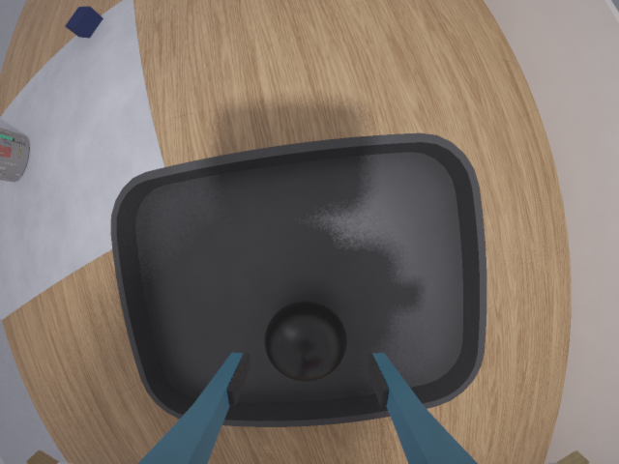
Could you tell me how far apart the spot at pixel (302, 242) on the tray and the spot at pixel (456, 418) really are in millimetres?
237

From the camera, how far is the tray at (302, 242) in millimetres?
212

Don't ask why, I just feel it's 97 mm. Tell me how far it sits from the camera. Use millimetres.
212

